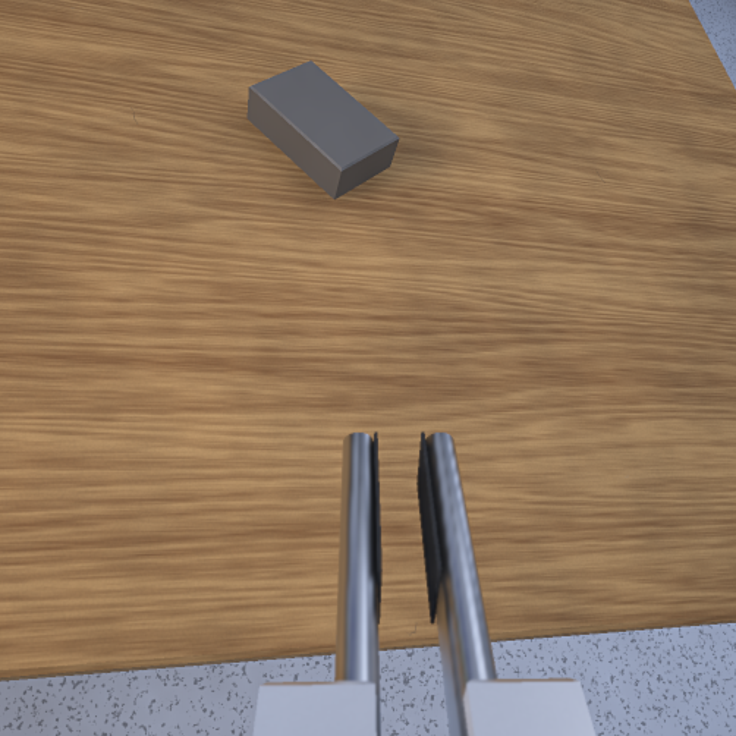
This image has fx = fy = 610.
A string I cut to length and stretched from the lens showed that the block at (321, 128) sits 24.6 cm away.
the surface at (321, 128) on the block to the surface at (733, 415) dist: 20.5 cm.
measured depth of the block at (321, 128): 24.6 cm.
